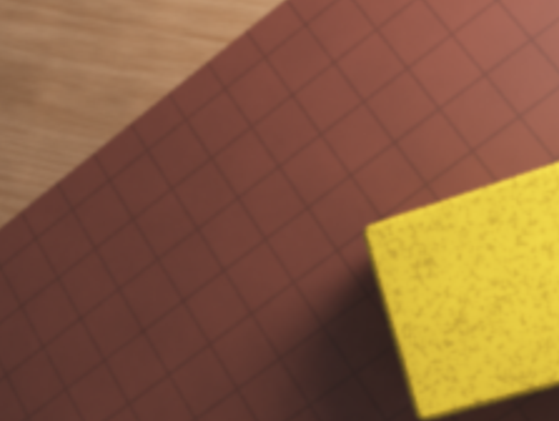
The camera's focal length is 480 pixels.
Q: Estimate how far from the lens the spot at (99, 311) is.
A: ~260 millimetres
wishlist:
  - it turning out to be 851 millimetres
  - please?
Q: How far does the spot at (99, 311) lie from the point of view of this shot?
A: ~260 millimetres
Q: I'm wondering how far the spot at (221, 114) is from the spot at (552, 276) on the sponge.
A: ~176 millimetres
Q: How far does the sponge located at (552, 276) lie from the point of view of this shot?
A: ~151 millimetres
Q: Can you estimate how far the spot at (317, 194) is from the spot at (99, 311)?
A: ~126 millimetres
